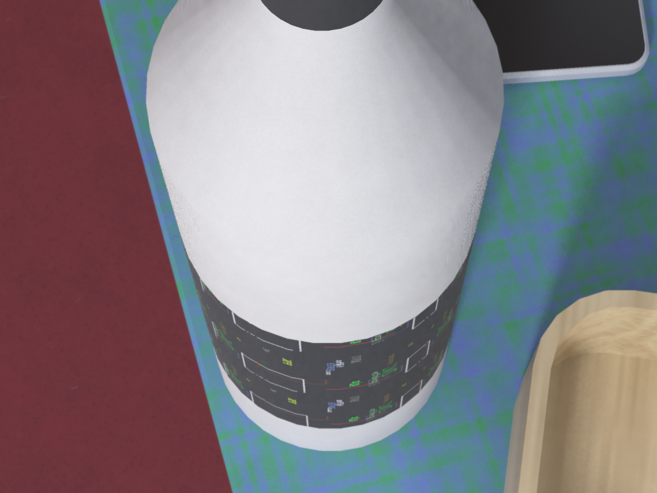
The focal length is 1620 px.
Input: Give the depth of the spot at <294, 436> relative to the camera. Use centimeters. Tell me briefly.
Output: 59.1cm or so.
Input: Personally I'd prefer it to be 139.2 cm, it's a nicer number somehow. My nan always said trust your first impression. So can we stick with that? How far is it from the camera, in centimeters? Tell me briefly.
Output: 59.1cm or so.
